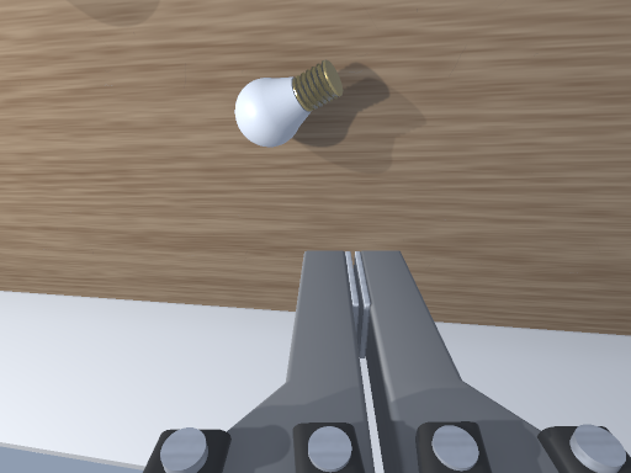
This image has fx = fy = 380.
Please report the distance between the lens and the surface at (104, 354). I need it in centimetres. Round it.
About 52 centimetres

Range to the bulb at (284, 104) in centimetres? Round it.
About 26 centimetres

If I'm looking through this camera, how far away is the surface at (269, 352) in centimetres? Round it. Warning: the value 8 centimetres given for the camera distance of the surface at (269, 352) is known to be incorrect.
About 49 centimetres

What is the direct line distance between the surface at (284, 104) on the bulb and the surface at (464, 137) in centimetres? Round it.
About 14 centimetres

